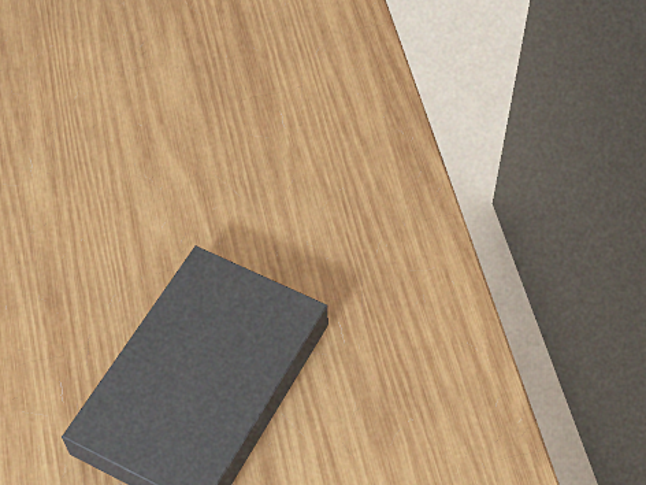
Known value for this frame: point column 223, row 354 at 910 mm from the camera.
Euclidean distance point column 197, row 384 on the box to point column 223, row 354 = 31 mm
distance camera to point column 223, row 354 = 910 mm
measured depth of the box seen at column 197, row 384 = 896 mm
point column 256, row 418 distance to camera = 880 mm
